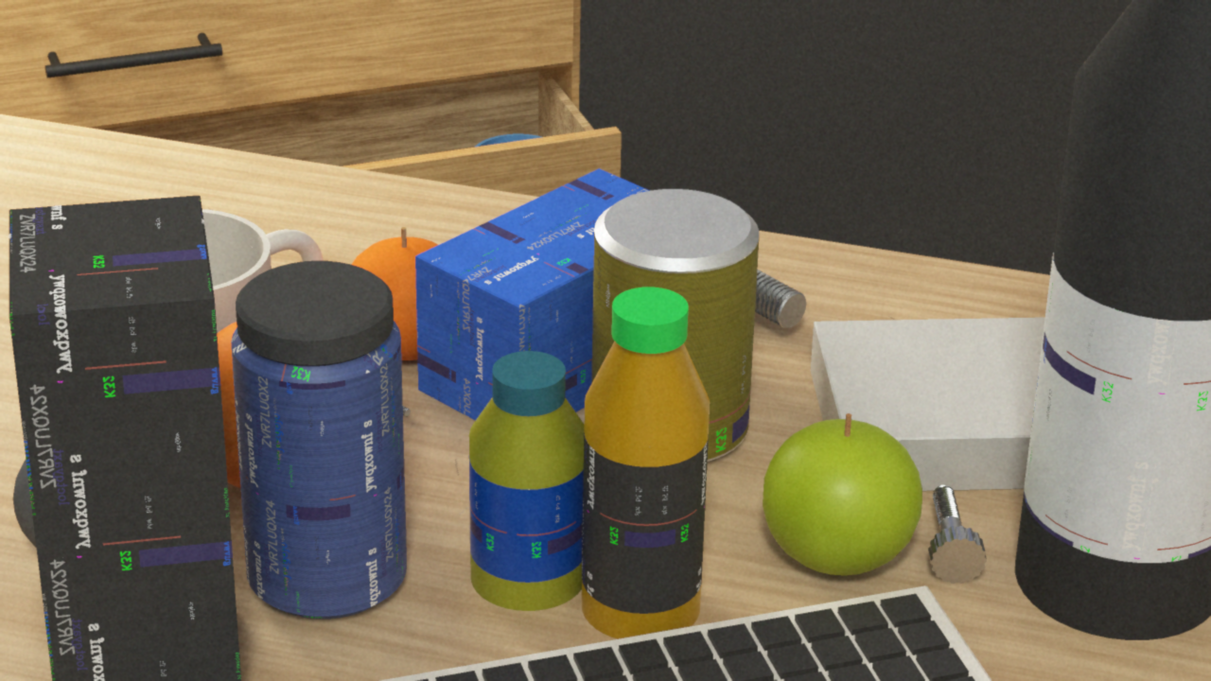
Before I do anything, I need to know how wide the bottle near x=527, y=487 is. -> I'd put it at 1.8 inches.
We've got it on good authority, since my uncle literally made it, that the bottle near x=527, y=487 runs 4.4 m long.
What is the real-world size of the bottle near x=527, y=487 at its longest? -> About 4.4 inches, going by the photo. Is 4.4 m a typo?
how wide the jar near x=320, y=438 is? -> It measures about 2.6 inches.
